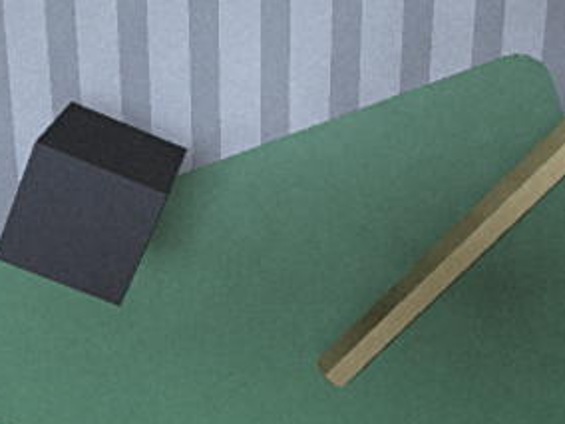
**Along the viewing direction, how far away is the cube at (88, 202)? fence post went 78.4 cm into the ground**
About 19.9 cm.

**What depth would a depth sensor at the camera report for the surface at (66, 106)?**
About 21.5 cm from the camera.

